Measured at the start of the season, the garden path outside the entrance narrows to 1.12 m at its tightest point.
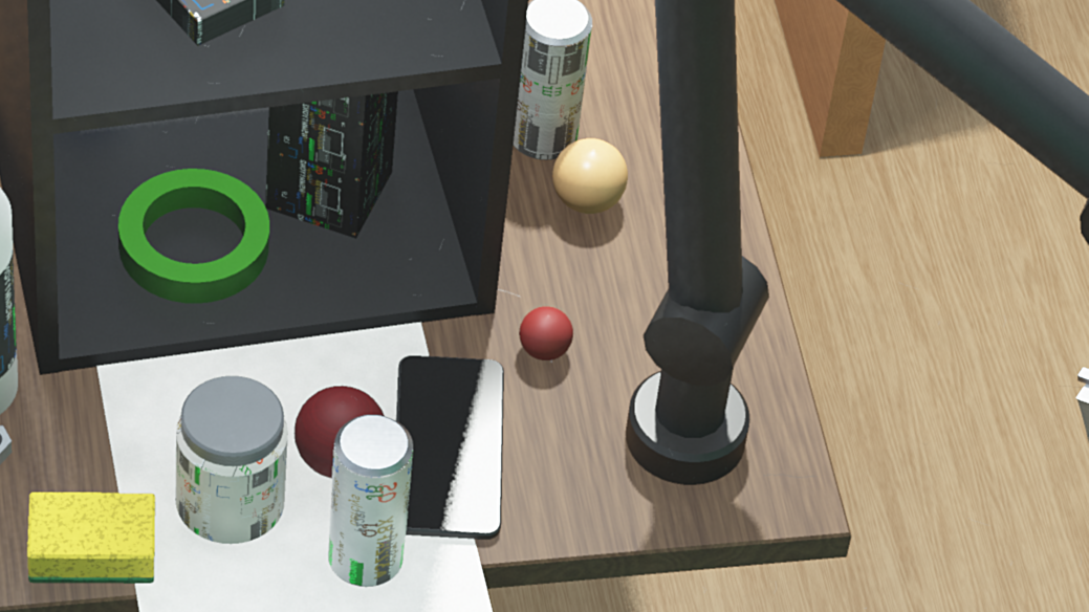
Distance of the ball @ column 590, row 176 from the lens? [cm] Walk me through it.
Actual size ≈ 5.6 cm
Opposite edges: (552, 176), (627, 176)
Apparent size = 627 − 552 = 75 px
Focal length ≈ 3850 px
Depth = focal length × actual size ÷ apparent size = 3850 × 5.6 ÷ 75 = 287.5 cm
